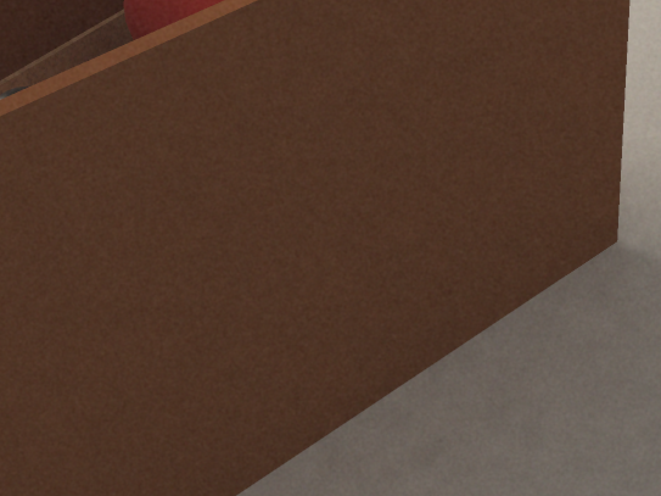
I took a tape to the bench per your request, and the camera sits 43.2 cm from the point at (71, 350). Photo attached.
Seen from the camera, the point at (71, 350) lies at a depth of 43.2 cm.
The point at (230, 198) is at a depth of 45.7 cm.
